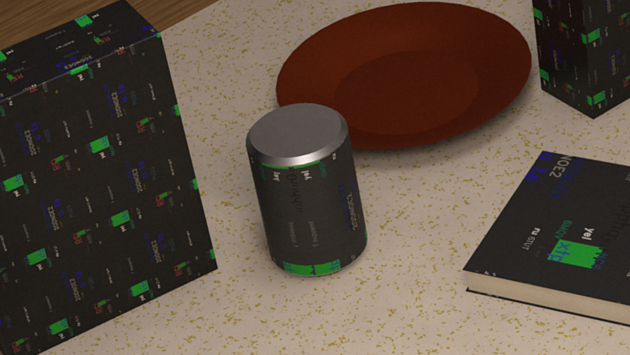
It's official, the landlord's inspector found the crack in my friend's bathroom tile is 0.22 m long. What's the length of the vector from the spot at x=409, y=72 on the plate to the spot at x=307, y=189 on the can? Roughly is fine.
0.3 m

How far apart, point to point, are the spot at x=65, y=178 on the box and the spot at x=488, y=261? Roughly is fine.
0.3 m

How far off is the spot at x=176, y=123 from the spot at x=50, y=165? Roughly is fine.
0.1 m

